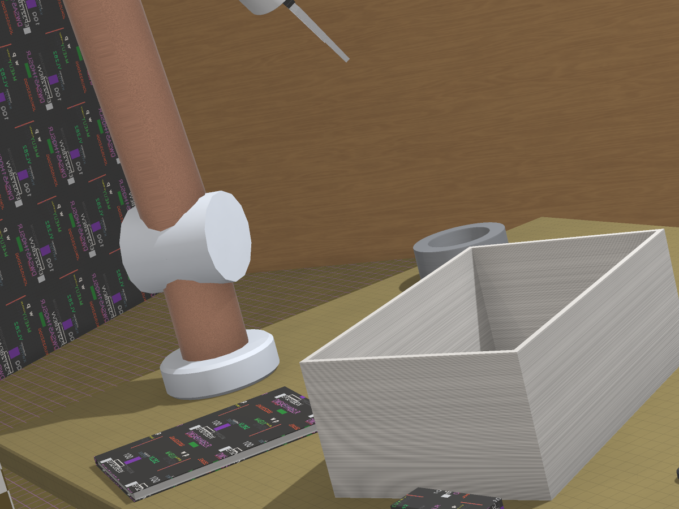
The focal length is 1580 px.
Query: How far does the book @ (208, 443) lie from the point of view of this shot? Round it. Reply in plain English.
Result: I'd say 149 cm.
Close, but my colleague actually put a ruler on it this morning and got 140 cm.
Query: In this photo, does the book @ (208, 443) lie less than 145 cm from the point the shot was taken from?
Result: Yep.
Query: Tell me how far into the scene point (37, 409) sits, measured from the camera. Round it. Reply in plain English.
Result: That's 438 cm.
